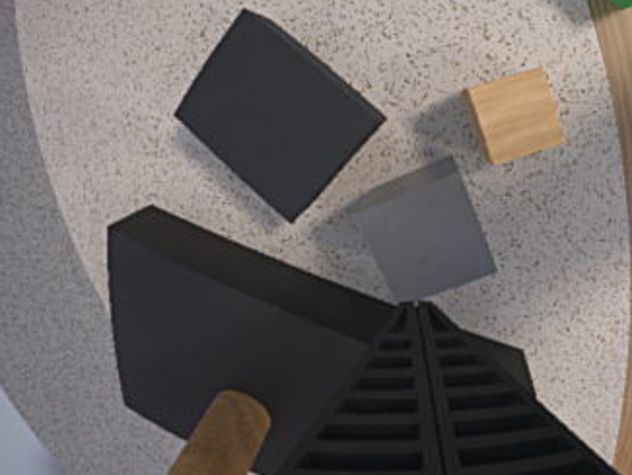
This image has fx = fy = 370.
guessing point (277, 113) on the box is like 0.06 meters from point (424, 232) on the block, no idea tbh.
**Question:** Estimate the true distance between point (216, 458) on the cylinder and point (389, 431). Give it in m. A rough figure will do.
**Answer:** 0.15

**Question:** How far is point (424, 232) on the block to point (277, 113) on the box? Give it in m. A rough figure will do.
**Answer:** 0.08

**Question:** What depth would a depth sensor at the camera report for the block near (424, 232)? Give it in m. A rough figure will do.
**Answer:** 0.14

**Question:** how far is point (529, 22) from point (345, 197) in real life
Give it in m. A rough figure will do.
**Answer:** 0.13

